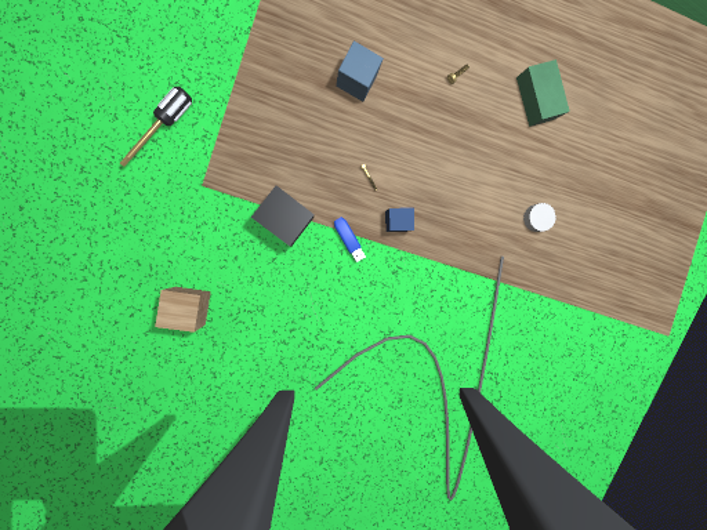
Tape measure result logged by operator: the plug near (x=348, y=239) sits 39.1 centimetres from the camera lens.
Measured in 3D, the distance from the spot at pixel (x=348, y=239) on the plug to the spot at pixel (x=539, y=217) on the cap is 23 centimetres.
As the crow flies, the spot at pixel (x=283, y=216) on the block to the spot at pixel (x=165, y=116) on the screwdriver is 15.8 centimetres.
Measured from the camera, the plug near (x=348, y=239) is 39.1 centimetres away.
